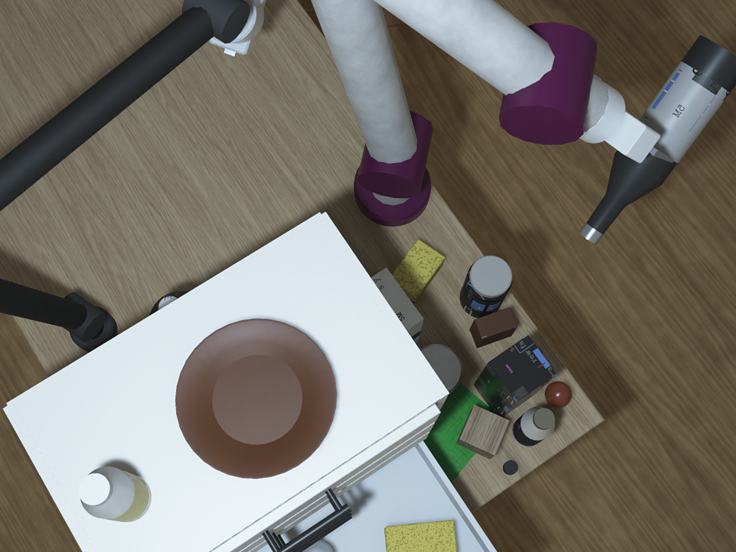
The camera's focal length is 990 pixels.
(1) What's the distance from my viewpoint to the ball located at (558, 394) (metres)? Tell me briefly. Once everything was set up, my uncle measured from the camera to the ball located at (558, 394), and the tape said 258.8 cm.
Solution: It's 2.588 metres away.
